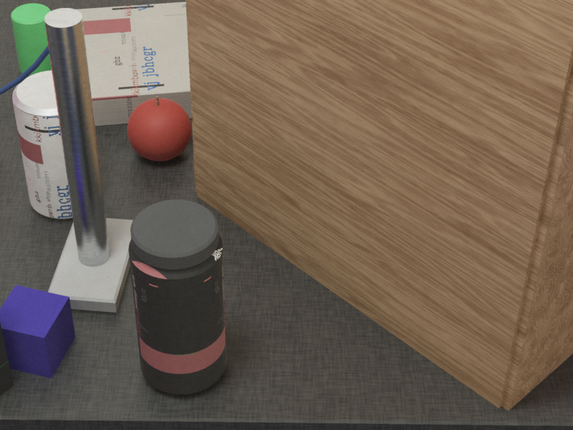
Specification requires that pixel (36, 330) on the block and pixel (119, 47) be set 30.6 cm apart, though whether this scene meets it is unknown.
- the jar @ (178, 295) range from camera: 82 cm
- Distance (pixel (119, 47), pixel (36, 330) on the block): 41.4 cm
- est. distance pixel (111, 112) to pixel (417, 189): 41.6 cm
